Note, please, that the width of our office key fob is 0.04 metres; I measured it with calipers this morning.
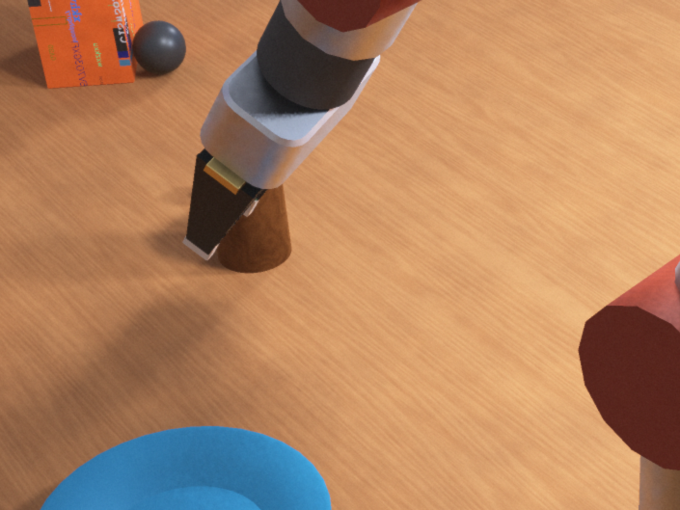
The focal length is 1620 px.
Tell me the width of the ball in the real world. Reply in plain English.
0.04 metres or so.

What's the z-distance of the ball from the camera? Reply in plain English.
The ball sits about 1.3 metres away.

